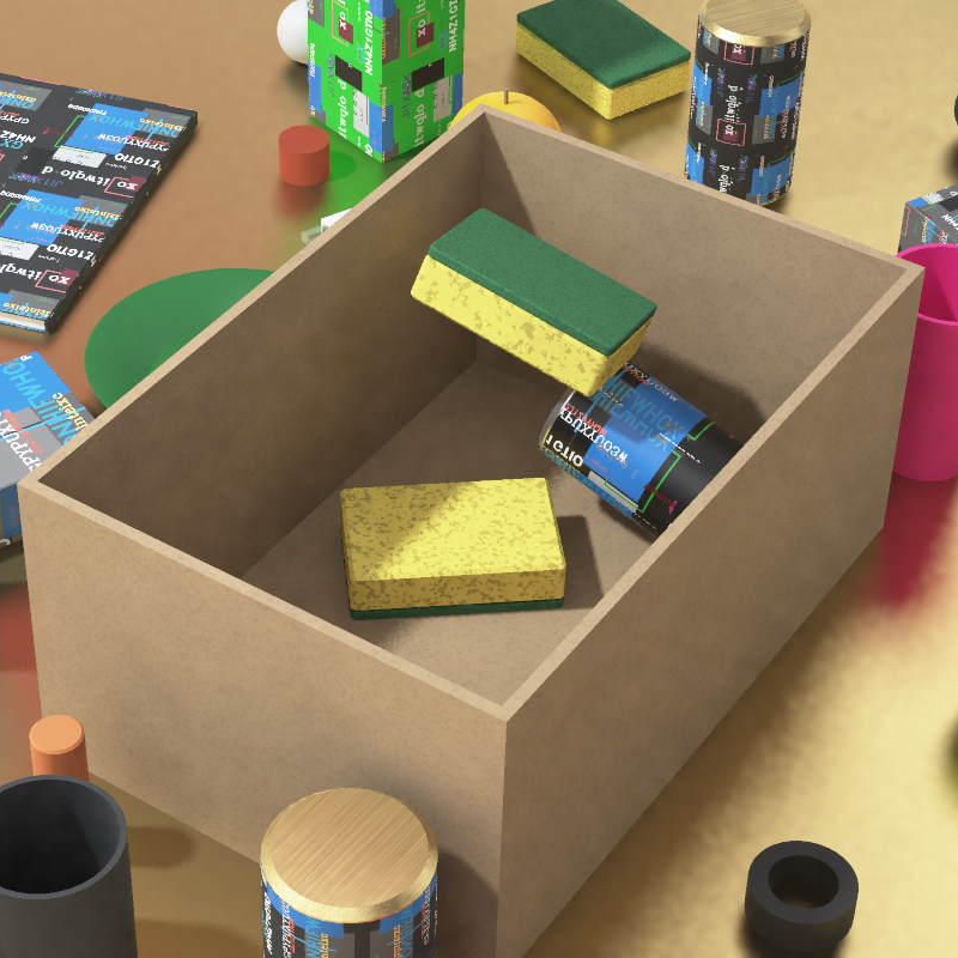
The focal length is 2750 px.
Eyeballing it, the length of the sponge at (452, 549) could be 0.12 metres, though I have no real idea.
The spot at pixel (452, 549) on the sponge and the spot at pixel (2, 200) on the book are 0.43 metres apart.
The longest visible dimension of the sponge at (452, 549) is 0.11 metres.
